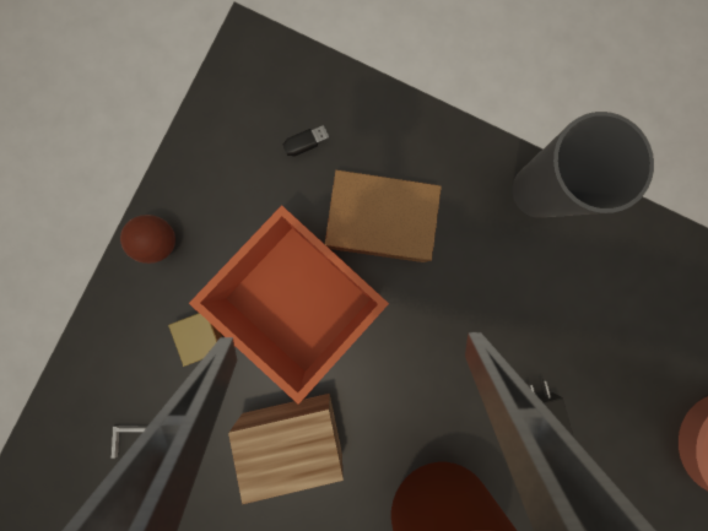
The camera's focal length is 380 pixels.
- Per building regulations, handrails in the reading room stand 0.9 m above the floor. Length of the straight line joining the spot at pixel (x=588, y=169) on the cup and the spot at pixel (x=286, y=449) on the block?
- 0.329 m
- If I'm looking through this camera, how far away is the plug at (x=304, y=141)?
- 0.332 m
